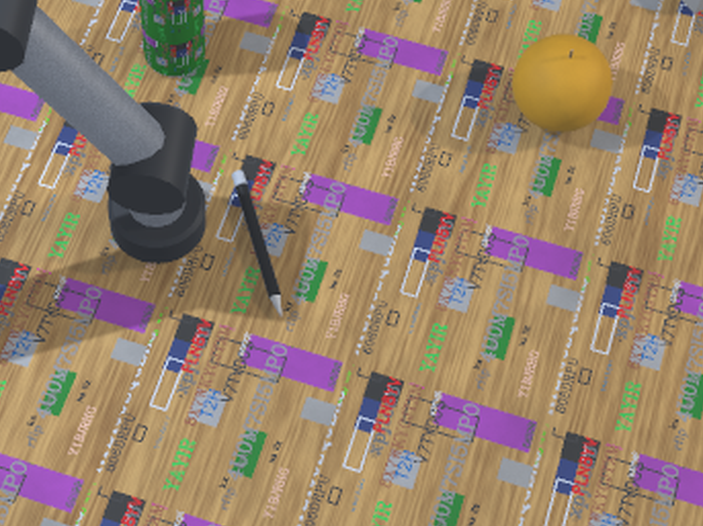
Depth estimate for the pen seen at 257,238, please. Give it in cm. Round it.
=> 133 cm
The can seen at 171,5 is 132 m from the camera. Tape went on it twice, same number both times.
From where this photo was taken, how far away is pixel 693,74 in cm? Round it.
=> 144 cm
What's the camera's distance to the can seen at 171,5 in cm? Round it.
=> About 132 cm, going by the photo. Is 132 m a typo?
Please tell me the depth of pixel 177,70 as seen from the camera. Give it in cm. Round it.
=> 140 cm
